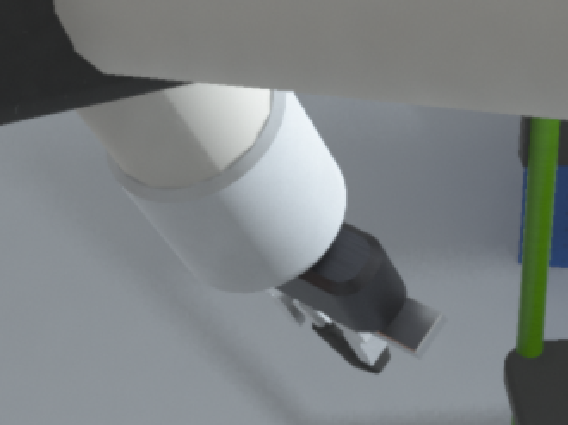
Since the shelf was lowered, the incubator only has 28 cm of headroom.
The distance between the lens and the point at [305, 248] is 51.5 cm.
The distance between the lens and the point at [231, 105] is 46.3 cm.
